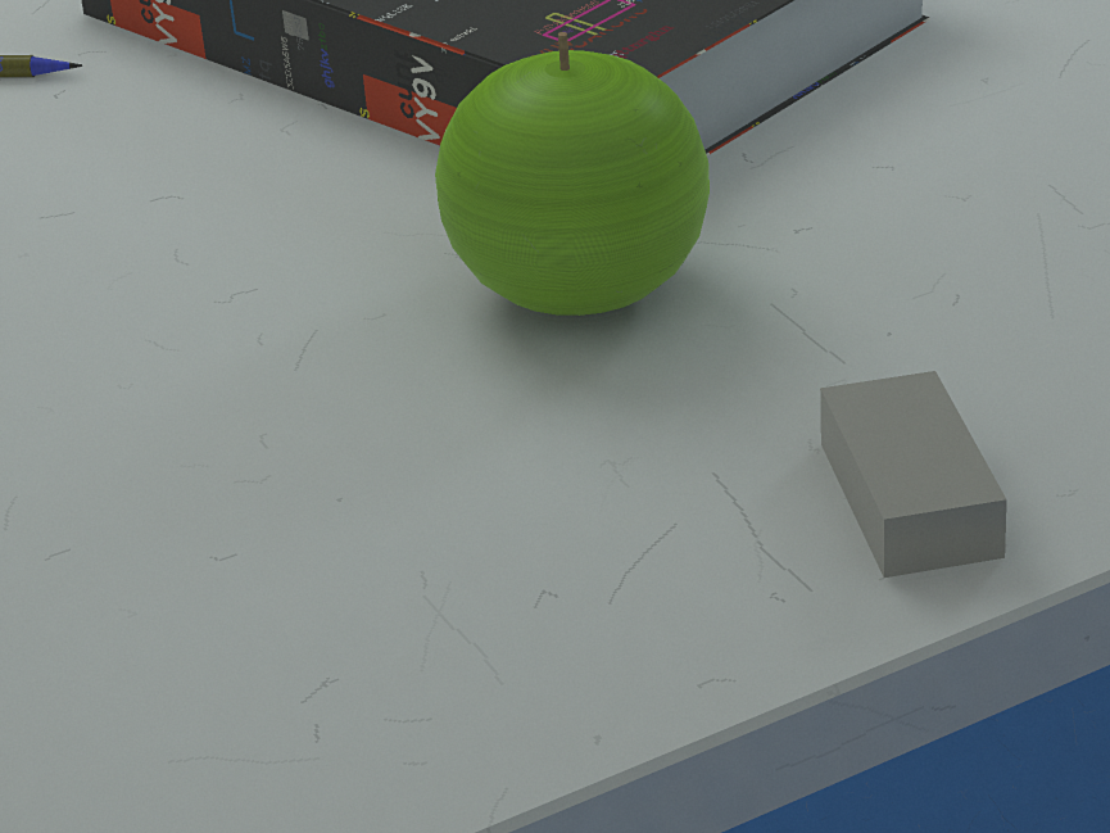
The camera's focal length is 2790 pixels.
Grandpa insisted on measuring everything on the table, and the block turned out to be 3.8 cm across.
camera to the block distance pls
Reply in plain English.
74.8 cm.

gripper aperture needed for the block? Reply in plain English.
3.8 cm

